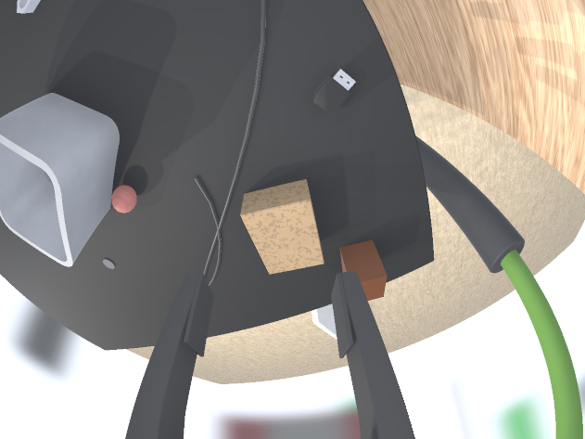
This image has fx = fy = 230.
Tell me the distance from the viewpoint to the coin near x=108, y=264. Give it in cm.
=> 24.8 centimetres
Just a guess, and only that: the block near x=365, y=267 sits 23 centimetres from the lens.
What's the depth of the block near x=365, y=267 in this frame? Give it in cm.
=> 22.2 centimetres
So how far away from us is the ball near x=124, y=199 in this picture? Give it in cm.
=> 16.5 centimetres
